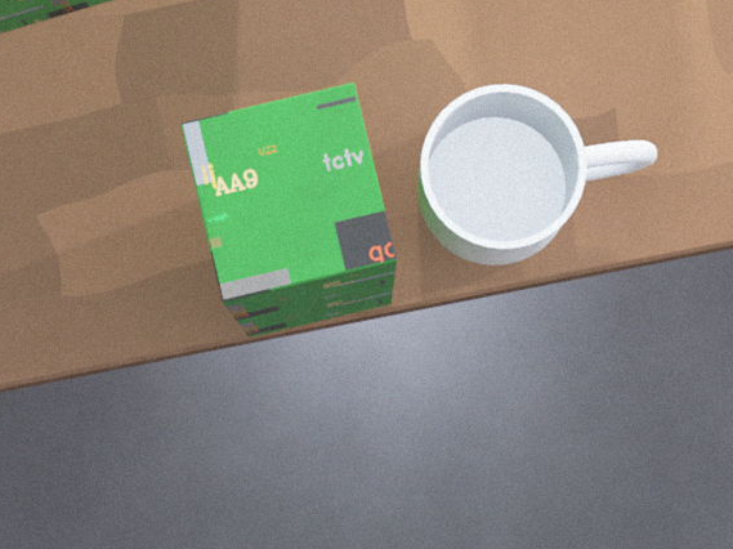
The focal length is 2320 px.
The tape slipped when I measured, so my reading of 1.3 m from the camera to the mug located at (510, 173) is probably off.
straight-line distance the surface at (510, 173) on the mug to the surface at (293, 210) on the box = 0.233 m
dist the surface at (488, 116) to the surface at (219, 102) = 0.13 m
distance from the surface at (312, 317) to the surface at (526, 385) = 0.822 m
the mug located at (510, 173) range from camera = 1.111 m
